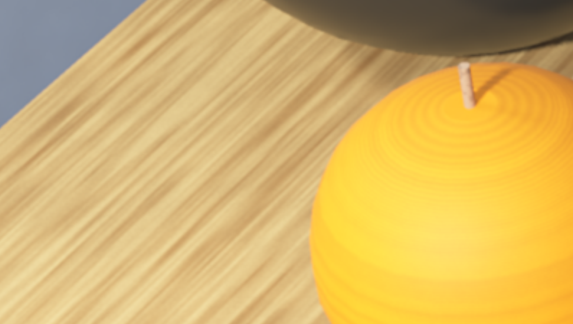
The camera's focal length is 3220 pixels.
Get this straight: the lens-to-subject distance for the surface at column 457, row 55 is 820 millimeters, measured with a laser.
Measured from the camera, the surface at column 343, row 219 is 687 millimeters away.
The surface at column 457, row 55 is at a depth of 820 millimeters.
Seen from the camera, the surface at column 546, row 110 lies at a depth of 685 millimeters.
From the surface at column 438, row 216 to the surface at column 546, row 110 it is 35 millimeters.
